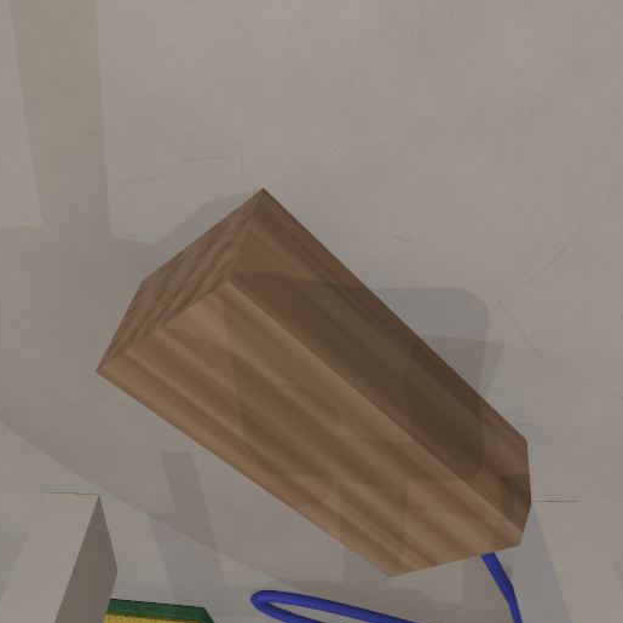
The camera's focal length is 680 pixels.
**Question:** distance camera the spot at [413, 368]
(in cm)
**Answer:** Its depth is about 15.8 cm.

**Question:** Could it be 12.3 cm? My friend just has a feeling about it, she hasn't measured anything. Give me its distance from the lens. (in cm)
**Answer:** It's 15.8 cm away.

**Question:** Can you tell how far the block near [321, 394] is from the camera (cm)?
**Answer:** Around 14.1 cm.

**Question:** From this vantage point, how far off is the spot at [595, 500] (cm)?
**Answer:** Around 20.1 cm.

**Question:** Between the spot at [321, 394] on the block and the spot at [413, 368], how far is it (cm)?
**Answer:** Roughly 2.8 cm in a straight line.

